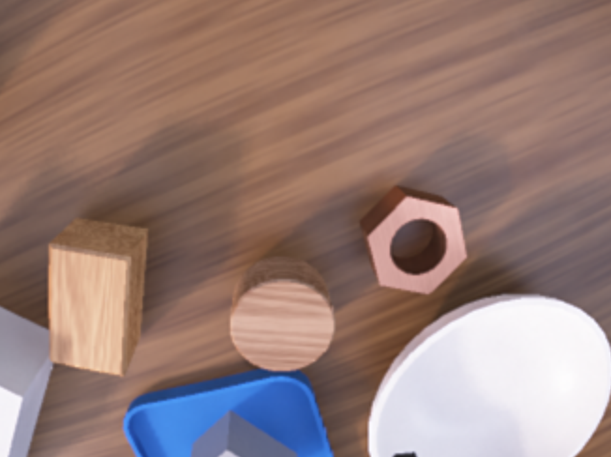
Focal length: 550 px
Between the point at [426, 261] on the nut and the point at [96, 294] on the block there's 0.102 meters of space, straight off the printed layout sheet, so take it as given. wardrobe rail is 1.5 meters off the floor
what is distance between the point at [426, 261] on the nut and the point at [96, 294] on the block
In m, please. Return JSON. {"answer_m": 0.102}
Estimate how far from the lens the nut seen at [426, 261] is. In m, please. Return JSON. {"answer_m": 0.175}
